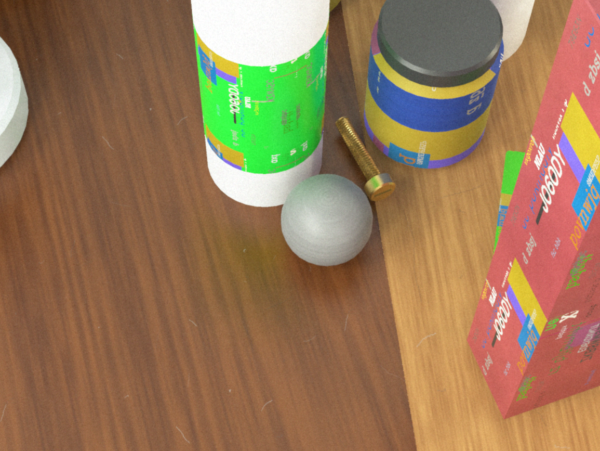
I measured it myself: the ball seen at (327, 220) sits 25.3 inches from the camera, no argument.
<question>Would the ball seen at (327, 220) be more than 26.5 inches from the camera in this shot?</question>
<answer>Nope.</answer>
